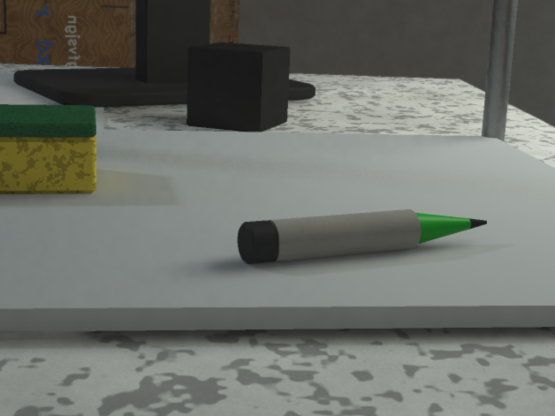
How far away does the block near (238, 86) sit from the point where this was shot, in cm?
64.7
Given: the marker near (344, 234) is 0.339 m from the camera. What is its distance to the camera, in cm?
33.9
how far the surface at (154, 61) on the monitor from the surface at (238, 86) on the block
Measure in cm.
16.4
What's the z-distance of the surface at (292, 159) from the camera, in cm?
51.7
